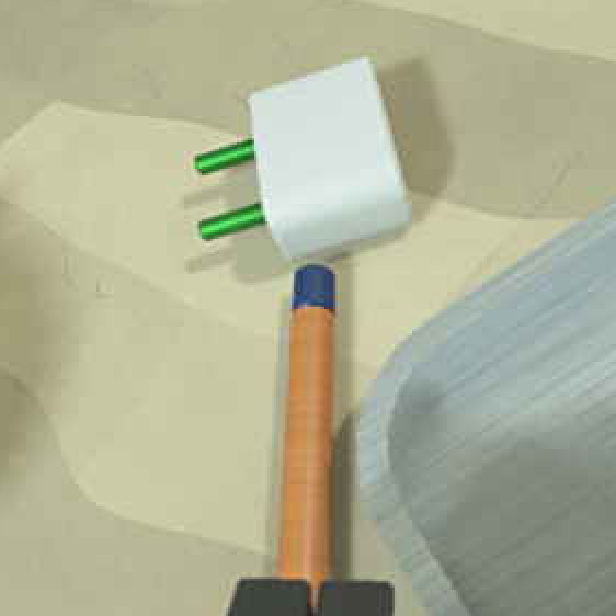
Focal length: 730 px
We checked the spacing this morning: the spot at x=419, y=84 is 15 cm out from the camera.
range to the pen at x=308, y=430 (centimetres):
11
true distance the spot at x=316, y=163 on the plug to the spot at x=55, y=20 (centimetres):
11
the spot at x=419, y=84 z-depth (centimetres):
15
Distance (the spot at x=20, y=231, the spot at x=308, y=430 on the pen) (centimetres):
9
